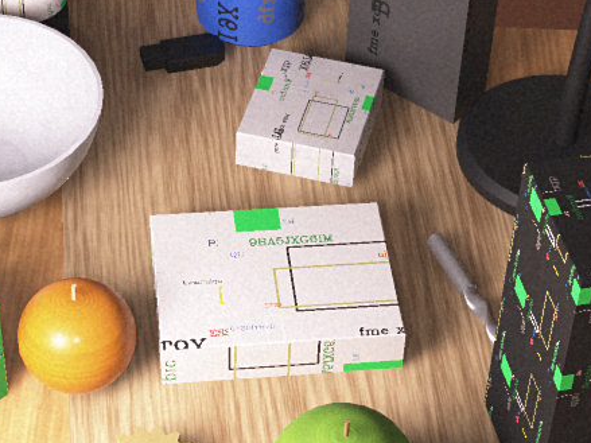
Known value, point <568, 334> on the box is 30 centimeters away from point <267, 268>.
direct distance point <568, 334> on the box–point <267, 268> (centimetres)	30
